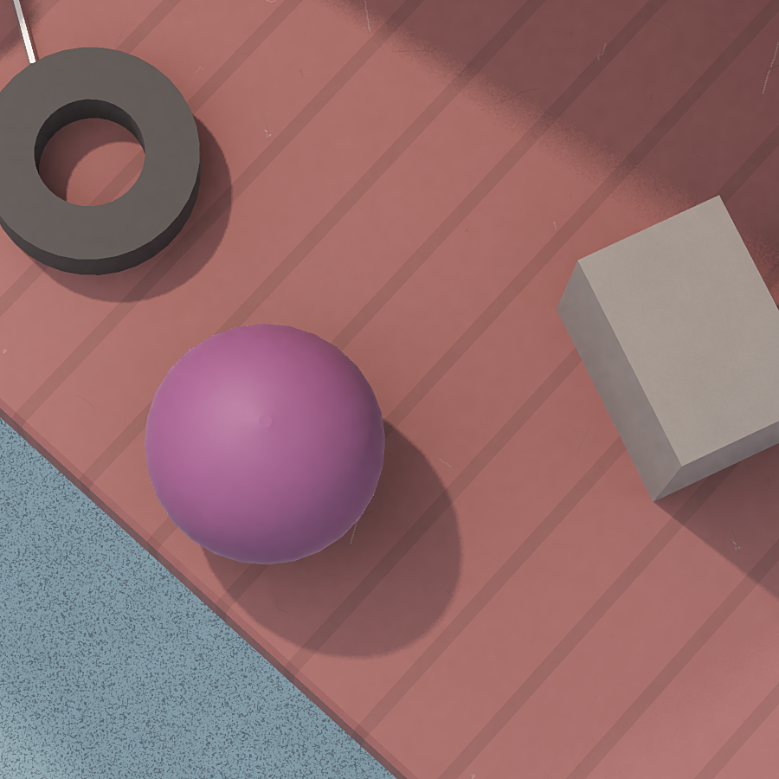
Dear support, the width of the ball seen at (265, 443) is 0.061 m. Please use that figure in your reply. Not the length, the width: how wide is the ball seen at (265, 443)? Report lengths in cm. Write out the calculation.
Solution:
Physical size = 6.1 cm (your figure)
So the width is 6.1 cm.
